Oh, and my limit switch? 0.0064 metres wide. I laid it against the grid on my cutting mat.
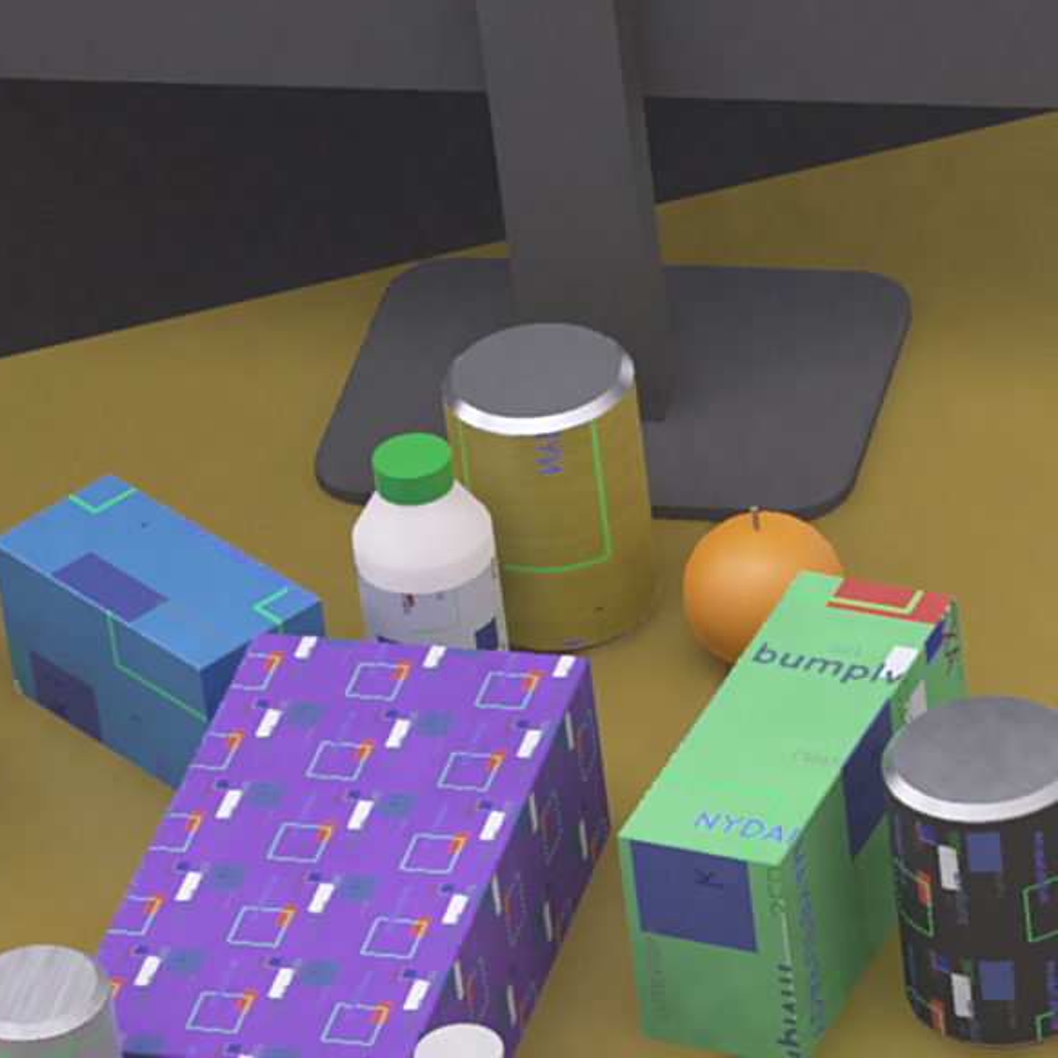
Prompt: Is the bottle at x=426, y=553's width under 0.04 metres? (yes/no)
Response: No

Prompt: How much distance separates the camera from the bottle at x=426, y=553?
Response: The distance from the camera to the bottle at x=426, y=553 is 3.45 metres.

